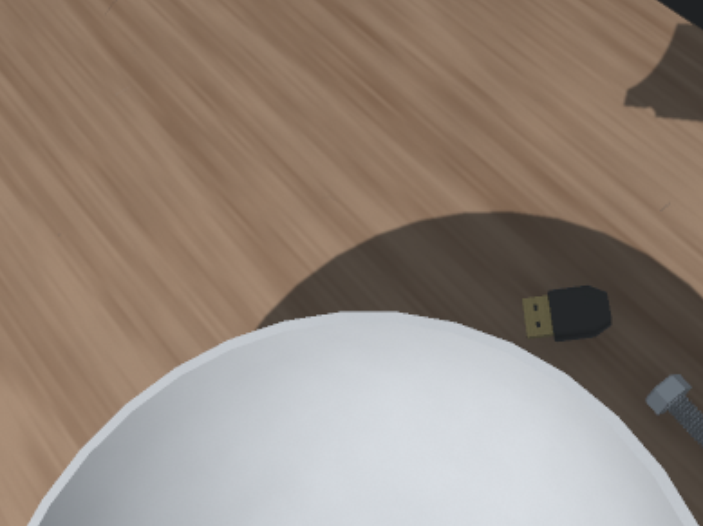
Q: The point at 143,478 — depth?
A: 10 in.
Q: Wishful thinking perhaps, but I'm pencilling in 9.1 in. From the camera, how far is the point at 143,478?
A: 10 in.
